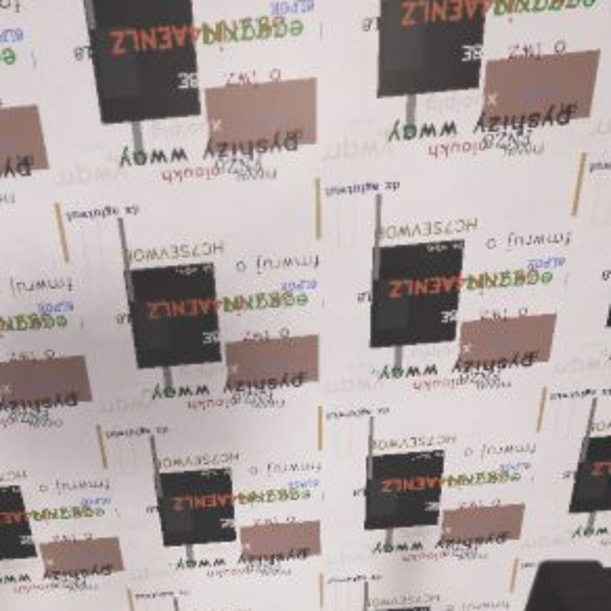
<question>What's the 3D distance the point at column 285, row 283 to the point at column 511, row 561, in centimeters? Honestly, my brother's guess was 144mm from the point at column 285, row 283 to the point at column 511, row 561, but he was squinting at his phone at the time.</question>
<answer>10.7 cm</answer>
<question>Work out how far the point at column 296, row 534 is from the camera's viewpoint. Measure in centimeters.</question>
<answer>18.3 cm</answer>
